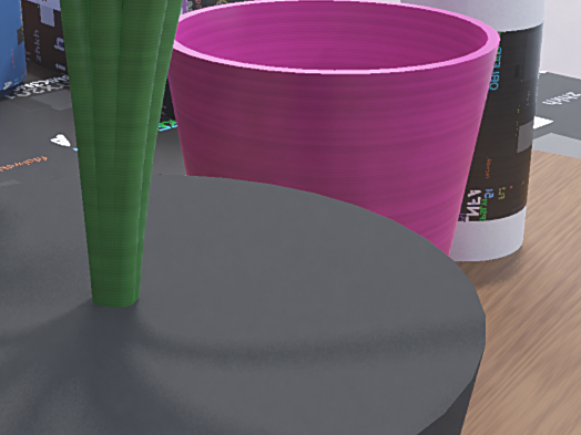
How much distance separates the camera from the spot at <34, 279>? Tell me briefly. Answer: The range from the camera to the spot at <34, 279> is 16.1 centimetres.
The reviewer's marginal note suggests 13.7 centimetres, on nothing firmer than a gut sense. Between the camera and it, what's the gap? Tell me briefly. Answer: The depth of the spot at <34, 279> is 16.1 centimetres.
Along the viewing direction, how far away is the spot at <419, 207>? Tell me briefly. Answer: The spot at <419, 207> is at a depth of 29.3 centimetres.
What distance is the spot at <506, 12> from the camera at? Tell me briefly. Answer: The distance from the camera to the spot at <506, 12> is 36.2 centimetres.
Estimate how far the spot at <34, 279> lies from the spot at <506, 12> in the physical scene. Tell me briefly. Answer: Measured in 3D, the distance from the spot at <506, 12> to the spot at <34, 279> is 23.8 centimetres.
